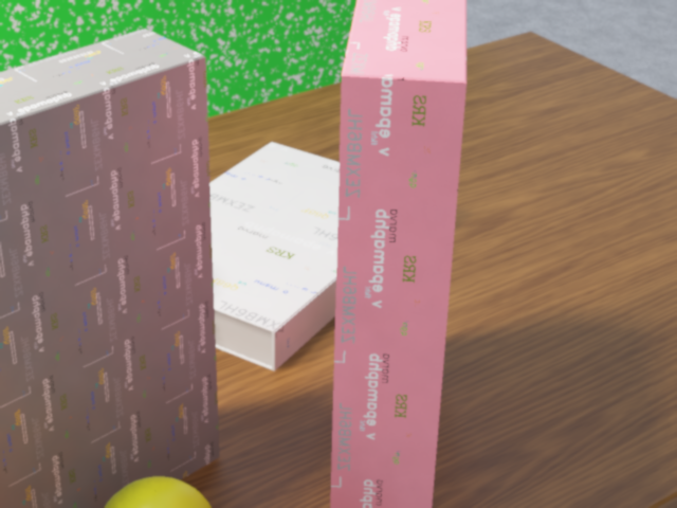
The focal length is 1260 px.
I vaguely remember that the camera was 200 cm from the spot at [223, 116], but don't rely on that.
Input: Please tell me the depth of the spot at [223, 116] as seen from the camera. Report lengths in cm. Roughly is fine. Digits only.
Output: 121
